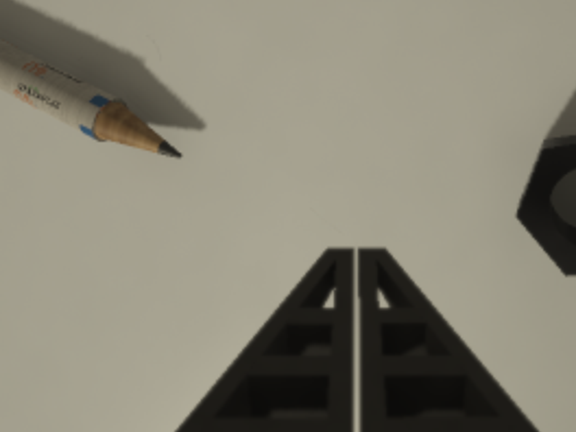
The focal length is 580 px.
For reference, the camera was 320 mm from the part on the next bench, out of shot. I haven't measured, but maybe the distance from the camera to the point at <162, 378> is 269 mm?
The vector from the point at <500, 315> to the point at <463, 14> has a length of 86 mm.
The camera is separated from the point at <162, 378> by 226 mm.
